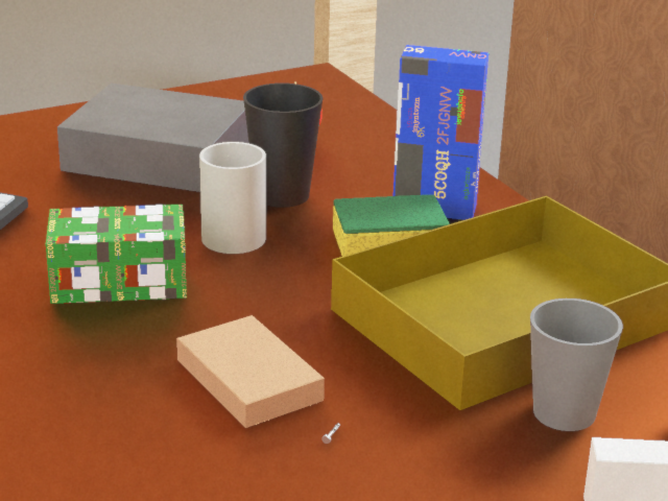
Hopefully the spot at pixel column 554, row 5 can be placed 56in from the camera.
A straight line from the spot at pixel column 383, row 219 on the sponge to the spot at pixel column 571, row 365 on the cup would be 13.5in long.
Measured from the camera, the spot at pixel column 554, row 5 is 74.3in away.
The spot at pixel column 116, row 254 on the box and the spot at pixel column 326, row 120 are 19.3in apart.
